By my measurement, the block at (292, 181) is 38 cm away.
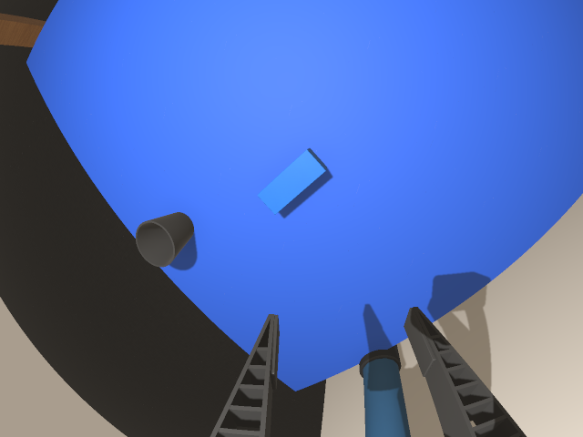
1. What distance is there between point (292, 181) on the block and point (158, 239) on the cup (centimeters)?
The segment joining point (292, 181) on the block and point (158, 239) on the cup has a length of 27 cm.
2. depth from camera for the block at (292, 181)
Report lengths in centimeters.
In camera coordinates, the block at (292, 181) has a depth of 38 cm.
